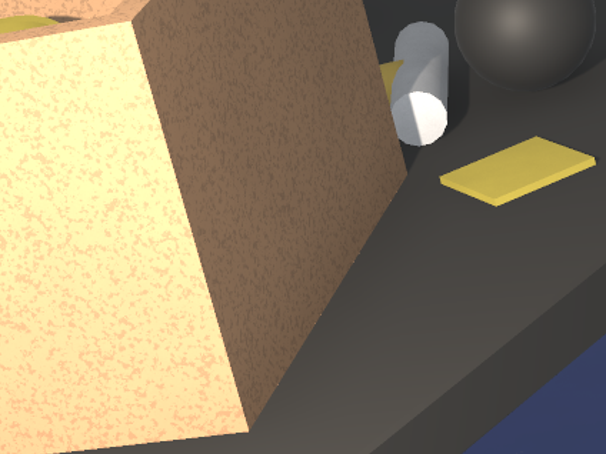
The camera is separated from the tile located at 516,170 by 137 cm.
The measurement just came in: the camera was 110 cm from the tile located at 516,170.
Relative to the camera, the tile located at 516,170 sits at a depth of 110 cm.
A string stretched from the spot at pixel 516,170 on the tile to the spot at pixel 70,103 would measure 23.1 cm.
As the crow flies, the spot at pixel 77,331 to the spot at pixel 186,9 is 10.5 cm.
